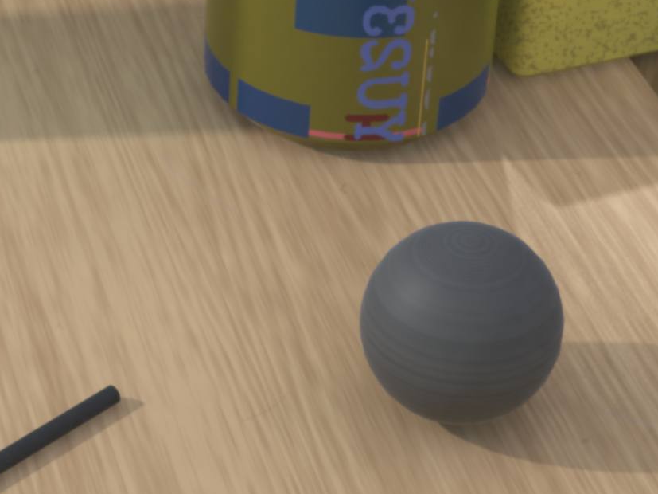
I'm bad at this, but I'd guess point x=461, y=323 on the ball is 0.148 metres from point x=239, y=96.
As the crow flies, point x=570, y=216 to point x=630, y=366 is 0.053 metres.
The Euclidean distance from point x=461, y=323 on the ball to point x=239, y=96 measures 0.12 metres.
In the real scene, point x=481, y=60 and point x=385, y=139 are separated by 0.03 metres, point to point.
